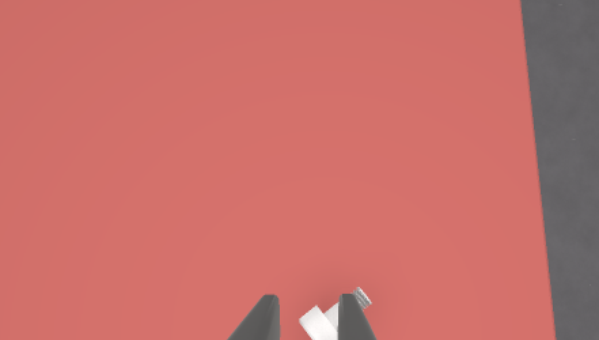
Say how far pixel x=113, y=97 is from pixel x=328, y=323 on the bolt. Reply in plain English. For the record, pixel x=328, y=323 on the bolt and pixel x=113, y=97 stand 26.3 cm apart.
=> 26.3 cm, as you mentioned.
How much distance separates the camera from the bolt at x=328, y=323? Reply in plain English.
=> 50.7 cm.
